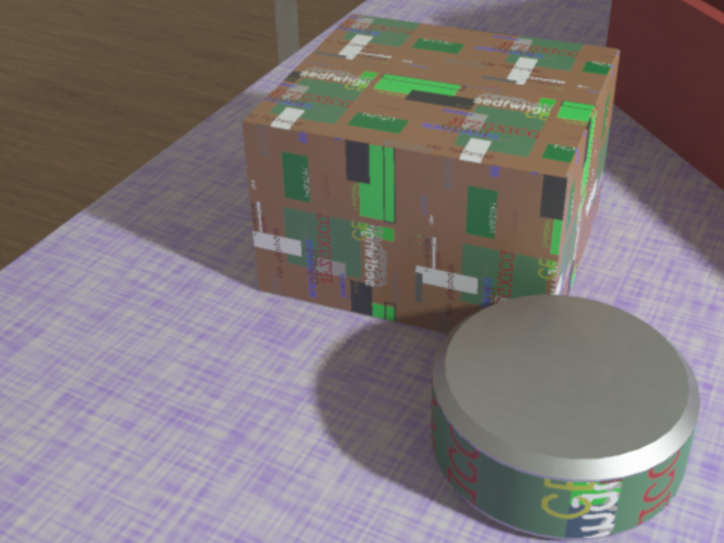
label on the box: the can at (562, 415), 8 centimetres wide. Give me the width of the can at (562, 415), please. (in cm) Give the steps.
Actual size: about 8.0 cm, as given
So the width is 8.0 cm.
